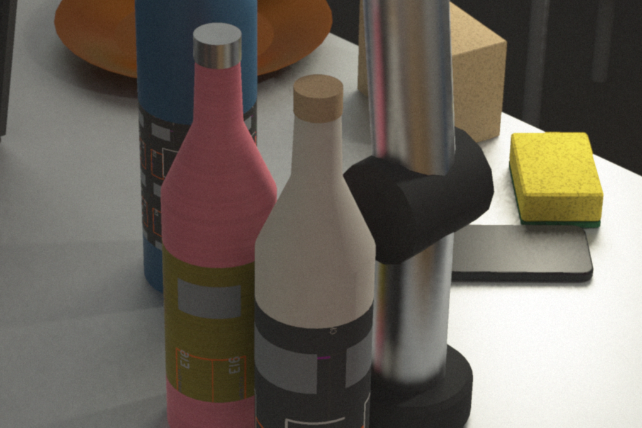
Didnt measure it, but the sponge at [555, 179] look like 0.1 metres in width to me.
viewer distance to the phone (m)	1.58
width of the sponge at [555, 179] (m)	0.07
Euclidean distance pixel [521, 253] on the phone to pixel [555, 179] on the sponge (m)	0.08
